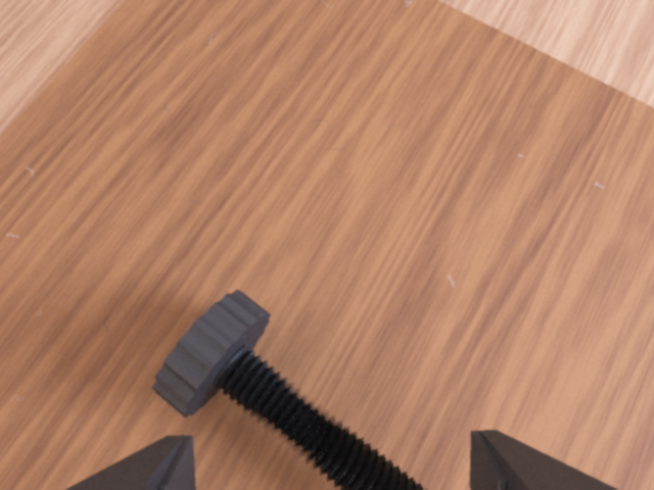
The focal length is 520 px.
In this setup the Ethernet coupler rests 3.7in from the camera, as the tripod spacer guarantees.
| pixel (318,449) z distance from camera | 7.1in. |
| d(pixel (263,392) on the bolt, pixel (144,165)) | 4.9in. |
